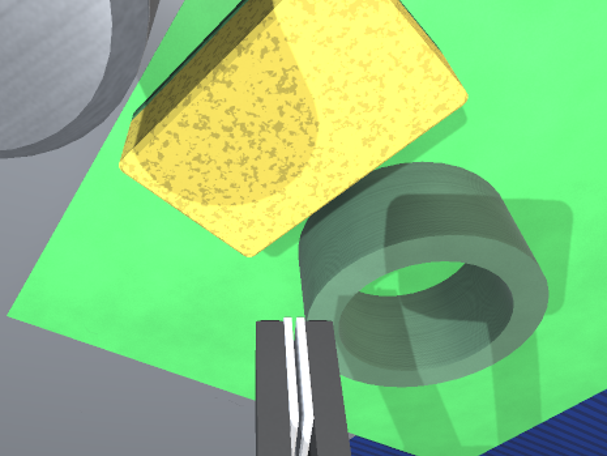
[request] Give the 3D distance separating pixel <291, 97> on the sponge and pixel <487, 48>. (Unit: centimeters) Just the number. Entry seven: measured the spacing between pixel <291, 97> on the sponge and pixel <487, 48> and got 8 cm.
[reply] 8
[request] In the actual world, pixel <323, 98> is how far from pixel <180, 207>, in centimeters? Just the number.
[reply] 6.3
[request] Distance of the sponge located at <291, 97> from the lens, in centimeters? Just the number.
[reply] 17
